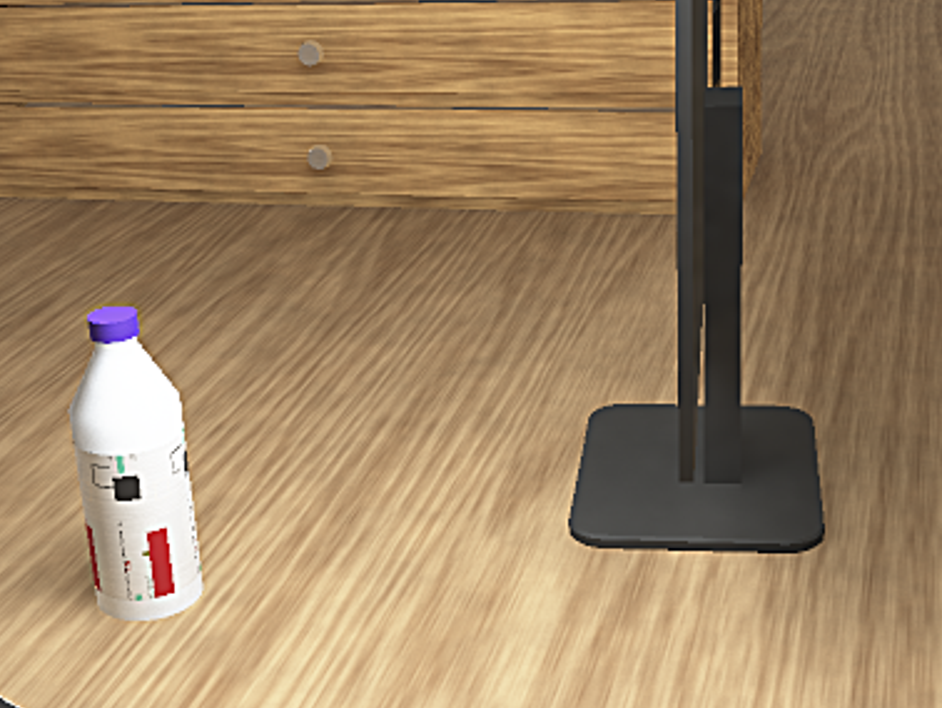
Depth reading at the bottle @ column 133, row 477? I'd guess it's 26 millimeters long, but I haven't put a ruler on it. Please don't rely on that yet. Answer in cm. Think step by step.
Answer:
Actual size ≈ 20.2 cm
Edge pixels: (110, 307), (154, 618)
Apparent size = √((154 - 110)² + (618 - 307)²) = 314 px
Focal length ≈ 1670 px
Depth = focal length × actual size / apparent size = 1670 × 20.2 / 314 = 107.4 cm
